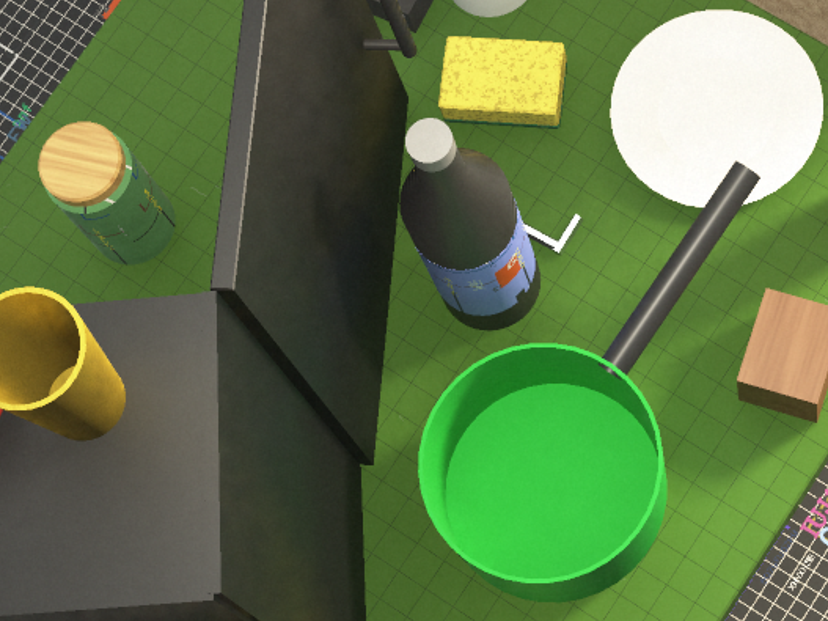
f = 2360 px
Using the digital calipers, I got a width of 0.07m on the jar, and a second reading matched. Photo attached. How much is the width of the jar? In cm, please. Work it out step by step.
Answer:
Real span = 7.0 cm, as given
So the width is 7.0 cm.
